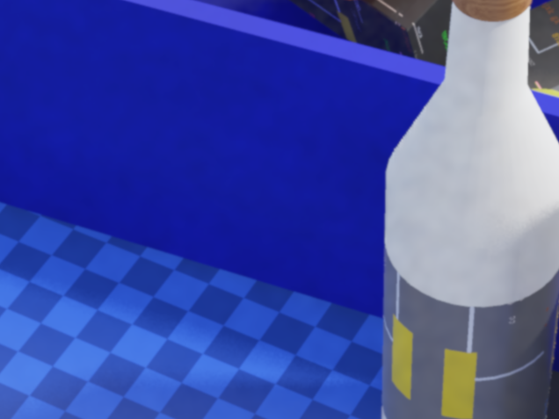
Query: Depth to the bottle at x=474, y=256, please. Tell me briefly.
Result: Depth: 0.8 m.
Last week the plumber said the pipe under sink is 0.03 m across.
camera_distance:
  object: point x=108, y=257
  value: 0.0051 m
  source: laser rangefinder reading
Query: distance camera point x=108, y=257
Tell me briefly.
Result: That 0.0051 m doesn't fit this picture. I'd estimate 1.04 m.
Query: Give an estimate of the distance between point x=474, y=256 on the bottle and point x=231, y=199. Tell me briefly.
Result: 0.22 m
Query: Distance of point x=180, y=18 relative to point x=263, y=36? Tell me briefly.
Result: They're about 0.04 m apart.
